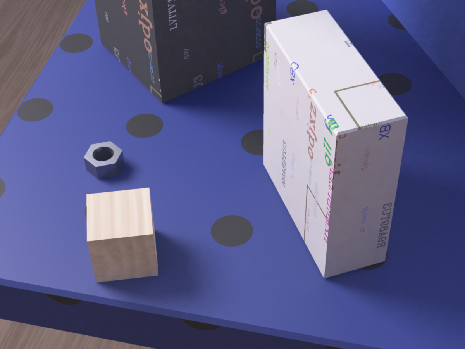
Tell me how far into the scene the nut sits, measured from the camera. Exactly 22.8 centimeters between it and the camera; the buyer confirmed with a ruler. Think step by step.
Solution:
Distance ≈ 22.8 cm (your figure)
So the depth is 22.8 cm.
